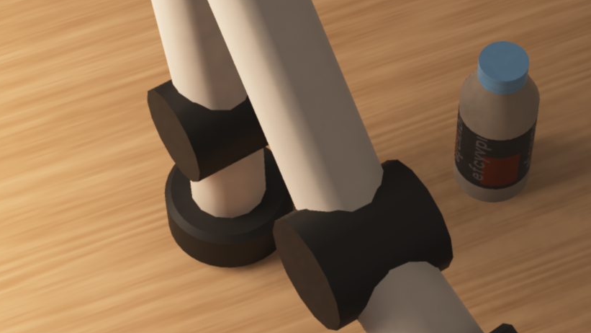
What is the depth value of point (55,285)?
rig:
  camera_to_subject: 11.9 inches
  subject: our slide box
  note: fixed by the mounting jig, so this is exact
Its depth is about 45.3 inches.
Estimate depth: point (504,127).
It's 43.8 inches away.
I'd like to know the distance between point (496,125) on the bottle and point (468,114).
~0.7 inches
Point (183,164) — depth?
Maybe 42.7 inches.
